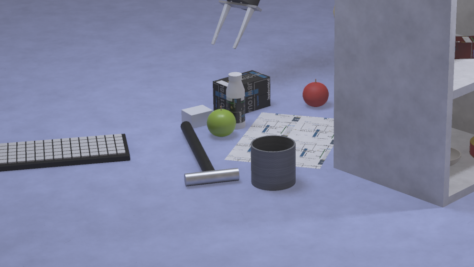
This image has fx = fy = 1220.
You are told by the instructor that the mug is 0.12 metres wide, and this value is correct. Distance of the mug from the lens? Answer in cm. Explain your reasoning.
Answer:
True span = 12.0 cm (from the question)
Opposite edges: (251, 162), (295, 162)
Apparent span = 295 - 251 = 44 px
Depth = focal length · true span / apparent span = 1220 · 12.0 / 44 = 332.7 cm
